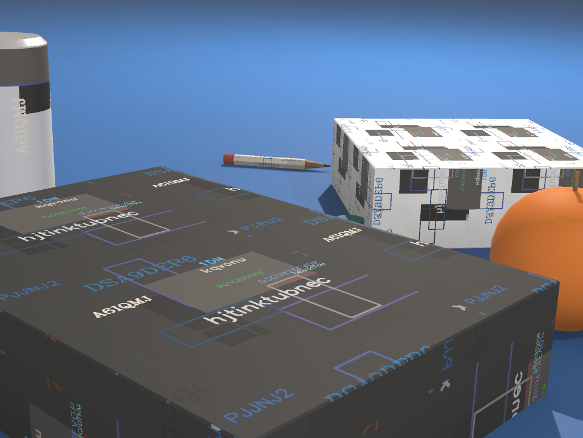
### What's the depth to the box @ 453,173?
About 23 inches

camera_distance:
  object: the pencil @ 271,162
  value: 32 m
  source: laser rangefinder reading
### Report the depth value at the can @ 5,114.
About 21 inches

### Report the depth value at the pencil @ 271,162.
Roughly 32 inches. The 32 m figure must have the wrong number or unit.

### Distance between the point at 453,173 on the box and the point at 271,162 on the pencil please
About 10 inches

